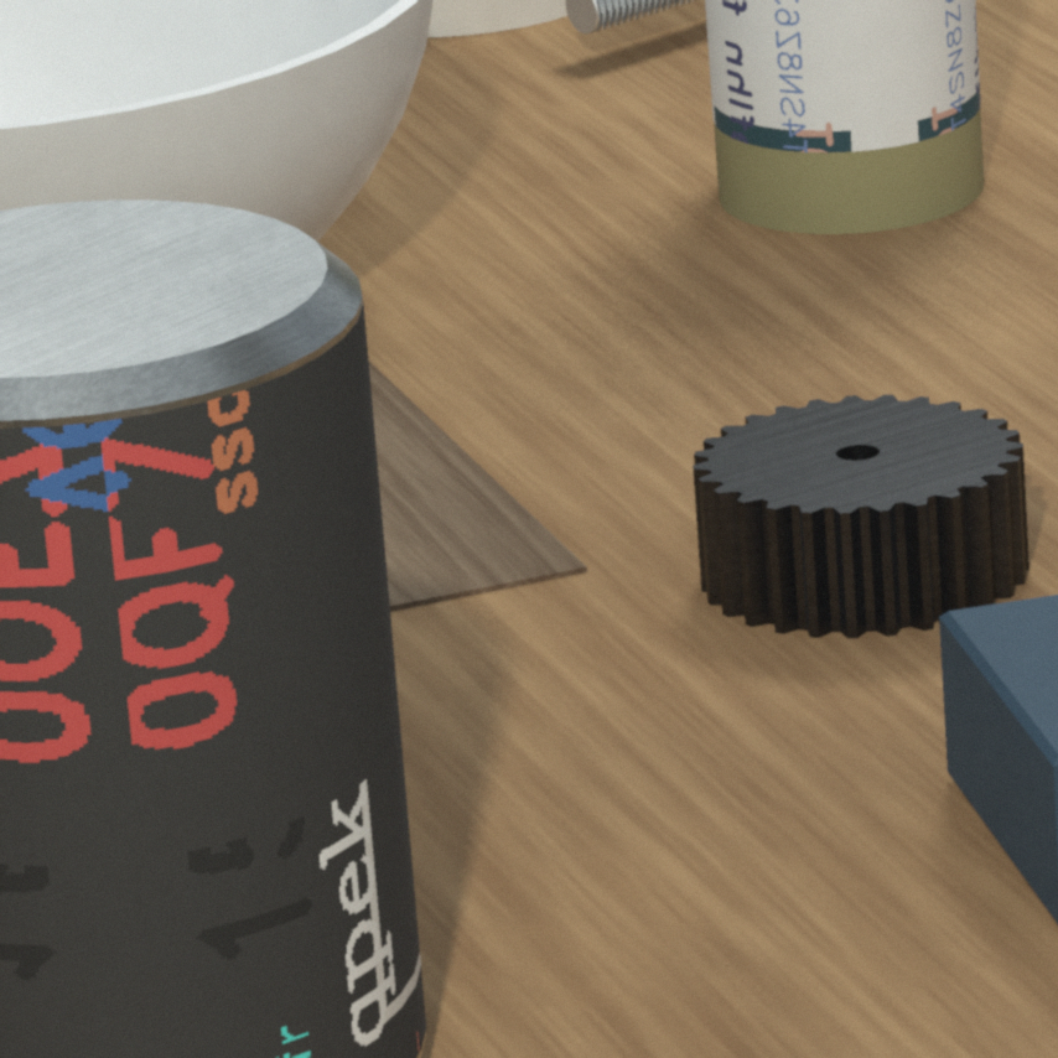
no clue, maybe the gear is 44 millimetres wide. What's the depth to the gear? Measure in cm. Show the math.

True size ≈ 5.0 cm
Opposite edges: (697, 526), (1026, 506)
Size in pixels = √((1026 - 697)² + (526 - 506)²) = 330 px
Focal length ≈ 6800 px
Depth = focal length · true size / size in pixels = 6800 · 5.0 / 330 = 103.0 cm
